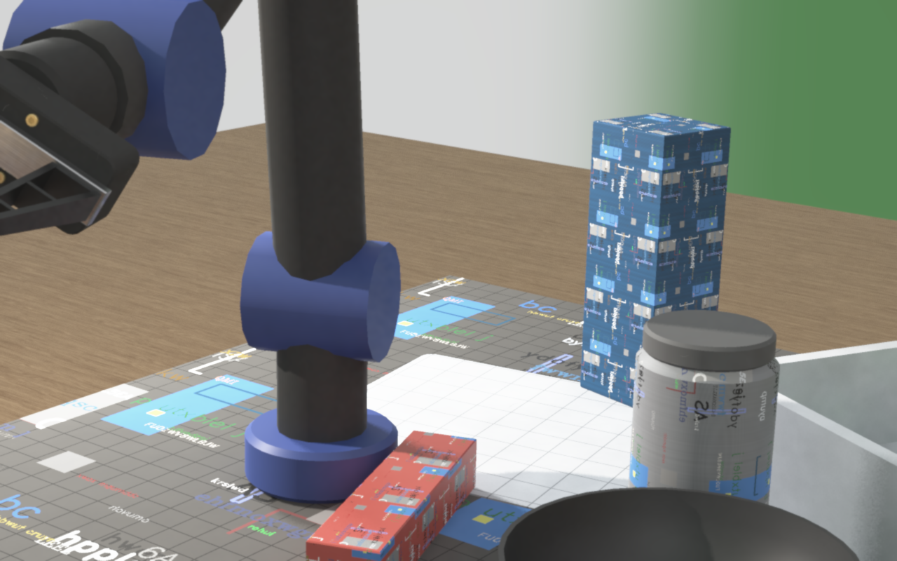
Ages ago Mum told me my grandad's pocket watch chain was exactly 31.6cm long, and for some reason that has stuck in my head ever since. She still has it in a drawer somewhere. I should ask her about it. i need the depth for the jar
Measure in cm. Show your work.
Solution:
Real size ≈ 8.2 cm
Edge pixels: (633, 398), (776, 410)
Size in the image = √((776 - 633)² + (410 - 398)²) = 144 px
Focal length ≈ 1640 px
Distance from the camera = focal length × real size / size in the image = 1640 × 8.2 / 144 = 93.4 cm
